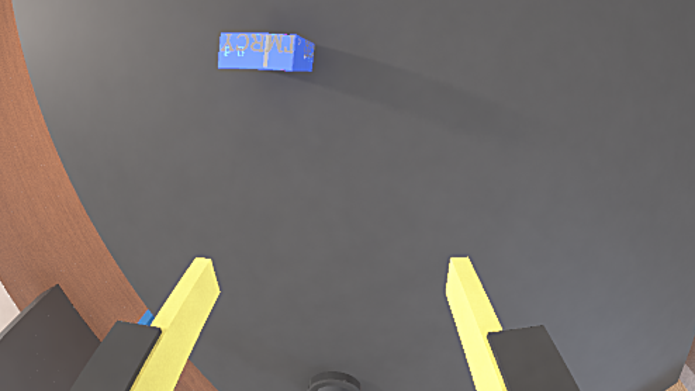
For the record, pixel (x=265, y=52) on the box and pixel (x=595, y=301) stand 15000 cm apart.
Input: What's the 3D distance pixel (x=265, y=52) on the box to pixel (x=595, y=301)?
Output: Roughly 57.9 cm. The 15000 cm figure must have the wrong number or unit.
